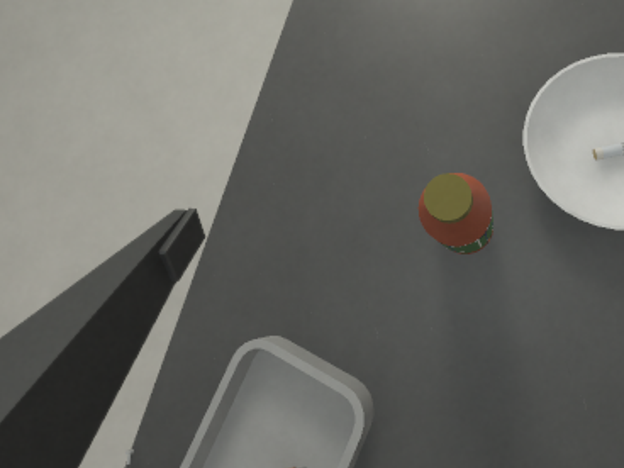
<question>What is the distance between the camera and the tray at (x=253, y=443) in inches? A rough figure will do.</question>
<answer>17 inches.</answer>
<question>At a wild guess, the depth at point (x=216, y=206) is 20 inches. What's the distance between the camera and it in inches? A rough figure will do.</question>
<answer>63 inches.</answer>
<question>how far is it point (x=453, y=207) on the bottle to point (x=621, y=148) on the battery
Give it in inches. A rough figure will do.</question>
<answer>8 inches.</answer>
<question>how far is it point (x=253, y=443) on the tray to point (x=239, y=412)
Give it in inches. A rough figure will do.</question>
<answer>1 inch.</answer>
